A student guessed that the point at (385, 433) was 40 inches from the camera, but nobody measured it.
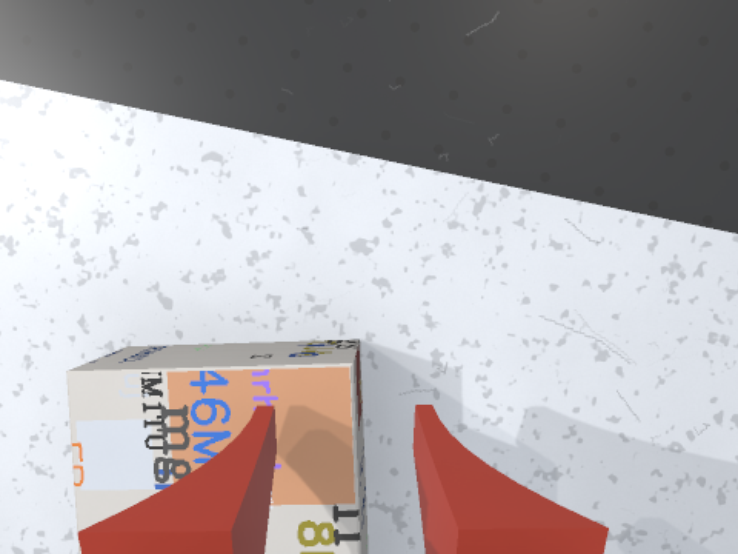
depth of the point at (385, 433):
8.2 inches
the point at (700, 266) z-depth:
7.9 inches
